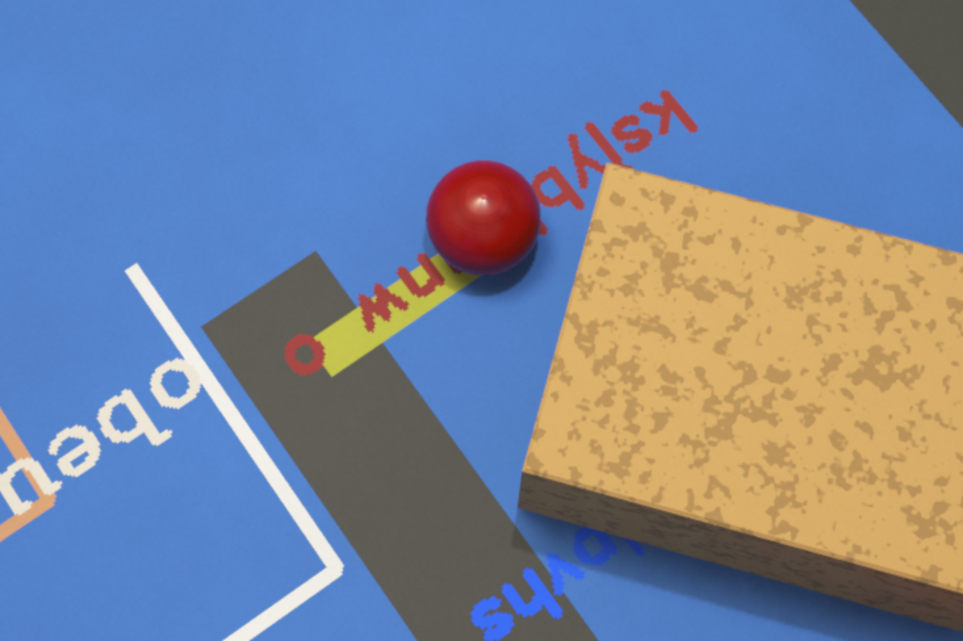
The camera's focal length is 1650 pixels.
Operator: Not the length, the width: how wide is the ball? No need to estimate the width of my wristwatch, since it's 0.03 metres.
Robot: 0.027 metres
